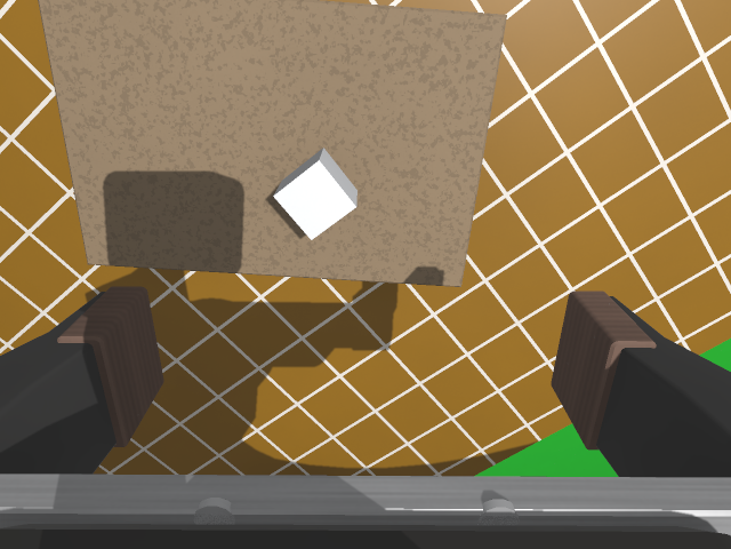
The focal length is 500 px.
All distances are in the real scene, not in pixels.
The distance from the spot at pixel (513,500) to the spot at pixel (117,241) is 18 cm.
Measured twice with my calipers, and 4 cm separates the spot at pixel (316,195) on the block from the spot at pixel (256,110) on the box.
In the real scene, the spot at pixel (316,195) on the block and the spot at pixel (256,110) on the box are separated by 4 cm, point to point.
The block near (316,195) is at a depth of 18 cm.
